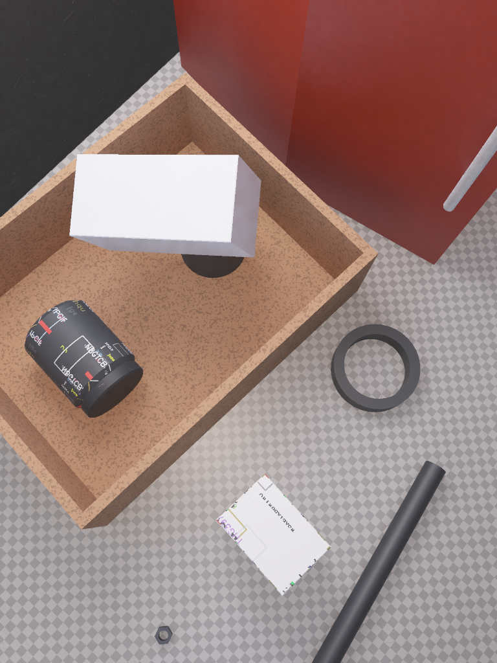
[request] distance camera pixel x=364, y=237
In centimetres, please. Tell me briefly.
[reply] It's roughly 80.4cm from the lens.
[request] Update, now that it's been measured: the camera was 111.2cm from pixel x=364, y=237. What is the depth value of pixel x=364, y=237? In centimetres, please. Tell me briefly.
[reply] It's 111.2cm away.
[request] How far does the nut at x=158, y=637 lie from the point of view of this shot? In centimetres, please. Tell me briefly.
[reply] 92.8cm.
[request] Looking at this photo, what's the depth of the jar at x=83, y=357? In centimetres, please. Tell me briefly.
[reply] That's 92.4cm.
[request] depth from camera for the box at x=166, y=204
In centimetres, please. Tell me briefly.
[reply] It's 82.4cm away.
